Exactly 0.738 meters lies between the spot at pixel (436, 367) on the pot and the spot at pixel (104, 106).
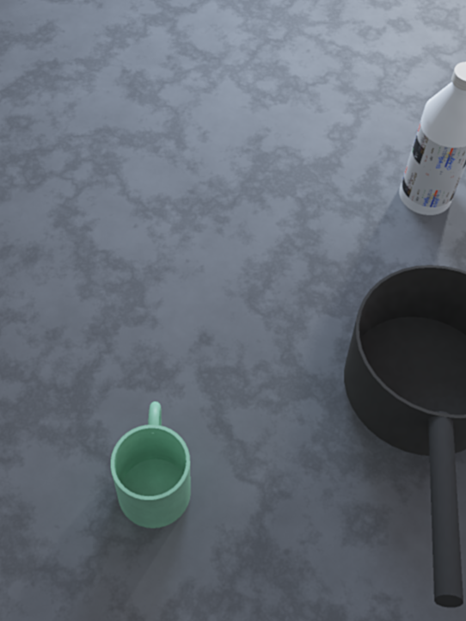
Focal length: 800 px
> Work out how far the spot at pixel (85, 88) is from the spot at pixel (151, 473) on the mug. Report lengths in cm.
75
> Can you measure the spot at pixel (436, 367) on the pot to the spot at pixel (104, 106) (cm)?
73.8
